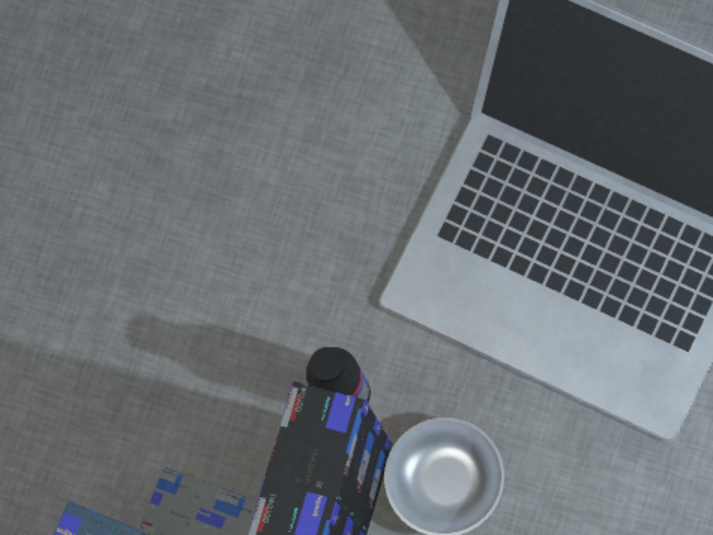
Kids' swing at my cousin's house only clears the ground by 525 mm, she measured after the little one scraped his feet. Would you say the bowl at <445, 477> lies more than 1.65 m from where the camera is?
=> Yes
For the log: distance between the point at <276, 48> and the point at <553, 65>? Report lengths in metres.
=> 0.3 m
